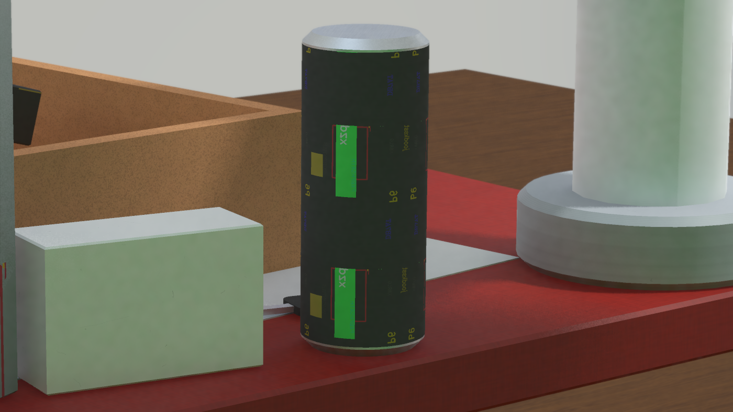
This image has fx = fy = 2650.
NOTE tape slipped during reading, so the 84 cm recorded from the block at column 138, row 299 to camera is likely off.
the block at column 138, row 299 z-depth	106 cm
